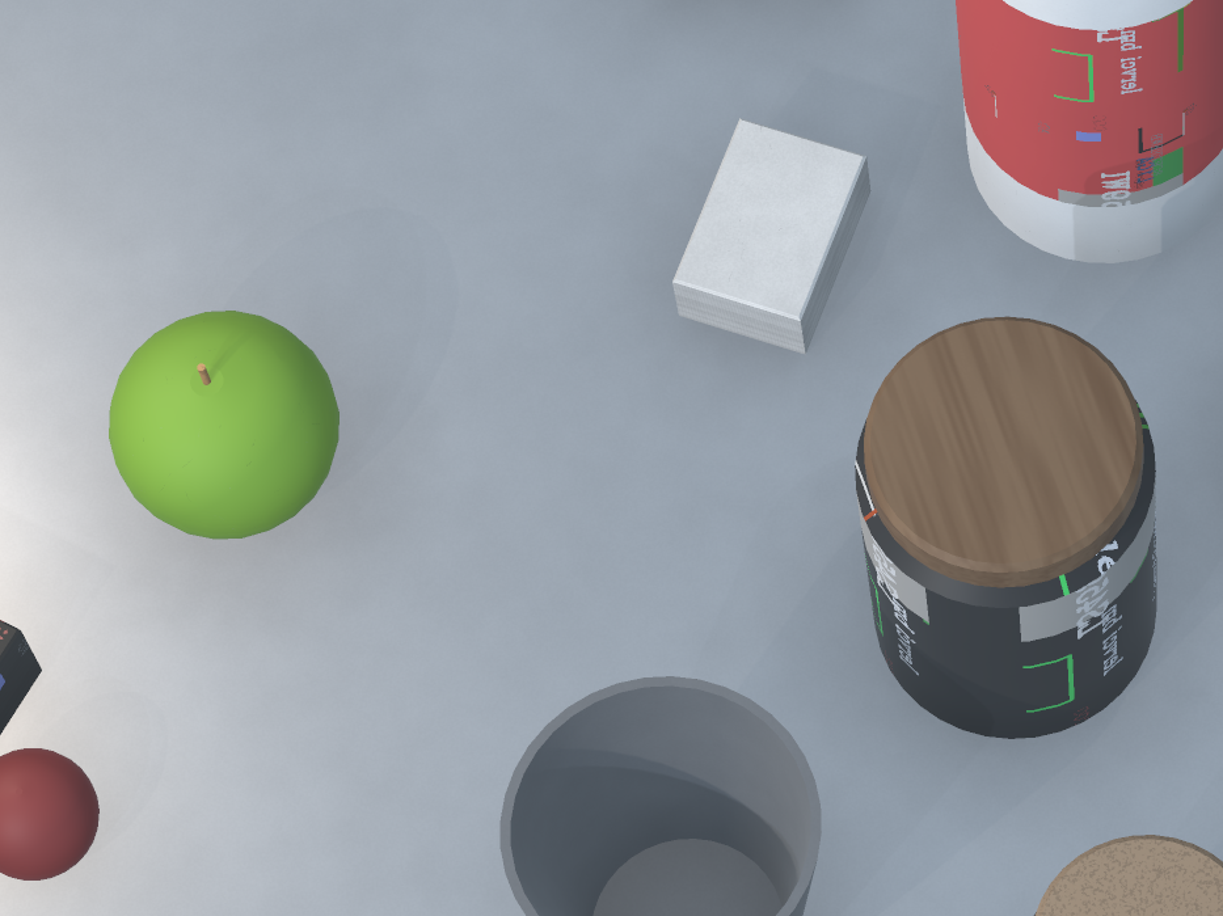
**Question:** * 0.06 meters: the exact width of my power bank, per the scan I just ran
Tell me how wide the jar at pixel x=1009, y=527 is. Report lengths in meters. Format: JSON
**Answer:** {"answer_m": 0.08}

